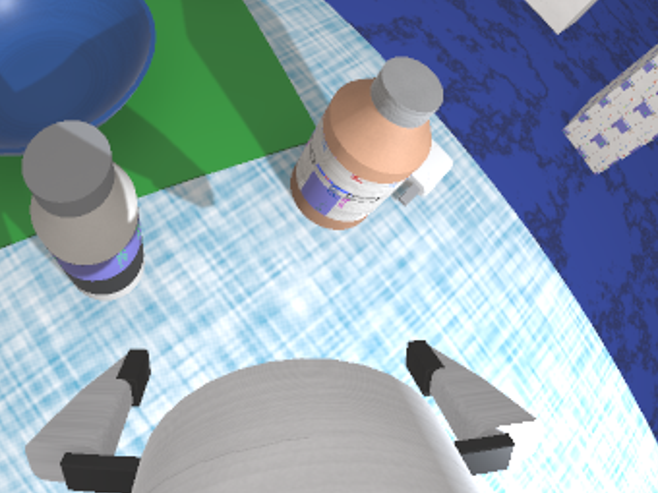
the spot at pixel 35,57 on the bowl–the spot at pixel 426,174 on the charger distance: 27 cm
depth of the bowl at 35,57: 26 cm
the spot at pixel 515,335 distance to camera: 31 cm
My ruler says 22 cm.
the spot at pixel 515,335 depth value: 22 cm
